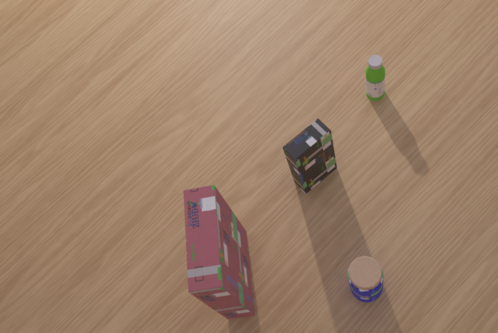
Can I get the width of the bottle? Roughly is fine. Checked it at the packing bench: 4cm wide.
4cm

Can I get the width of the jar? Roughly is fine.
6cm

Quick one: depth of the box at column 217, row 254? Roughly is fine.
88cm

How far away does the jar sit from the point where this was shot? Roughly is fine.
95cm

